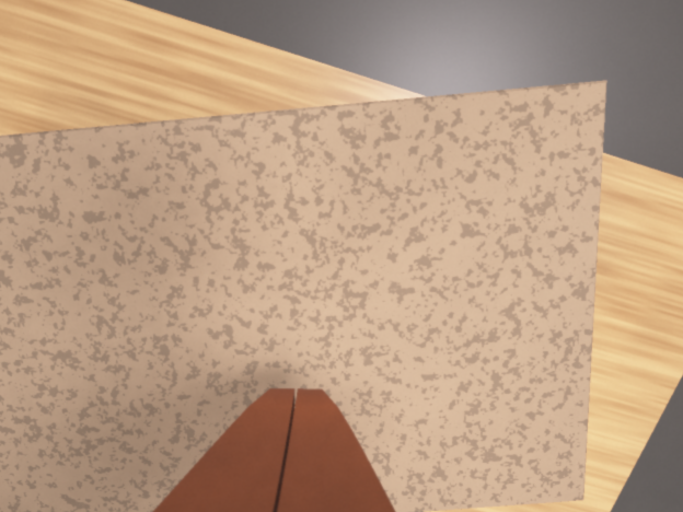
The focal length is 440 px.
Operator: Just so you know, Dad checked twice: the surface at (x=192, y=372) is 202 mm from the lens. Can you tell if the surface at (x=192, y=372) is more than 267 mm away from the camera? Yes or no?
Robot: no
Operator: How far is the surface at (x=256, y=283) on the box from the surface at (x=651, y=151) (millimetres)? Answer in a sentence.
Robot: It comes to 272 mm.
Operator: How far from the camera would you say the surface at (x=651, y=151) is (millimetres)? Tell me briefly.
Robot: Depth: 294 mm.
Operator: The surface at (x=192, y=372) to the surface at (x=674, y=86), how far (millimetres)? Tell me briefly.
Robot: 332 mm
